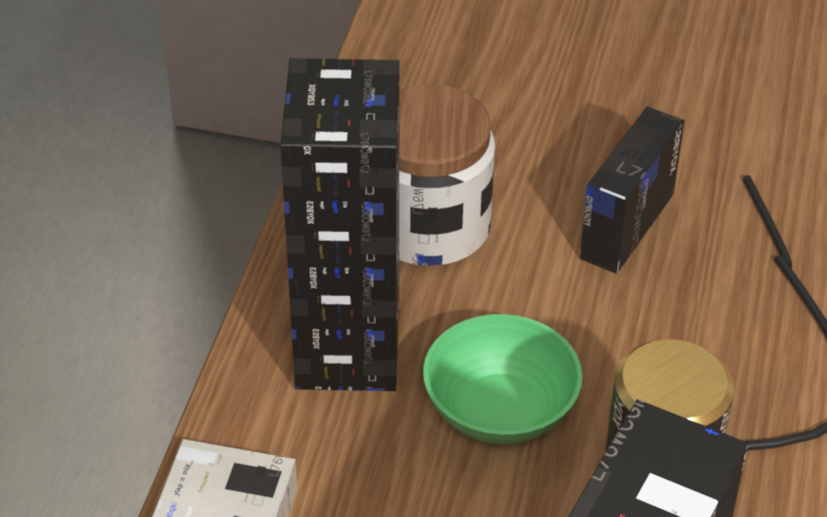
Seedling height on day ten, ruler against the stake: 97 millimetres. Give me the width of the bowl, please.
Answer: 97 millimetres
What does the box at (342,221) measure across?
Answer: 66 millimetres
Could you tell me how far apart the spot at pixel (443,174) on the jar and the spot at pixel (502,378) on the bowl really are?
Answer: 136 millimetres
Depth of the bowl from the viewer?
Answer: 1185 millimetres
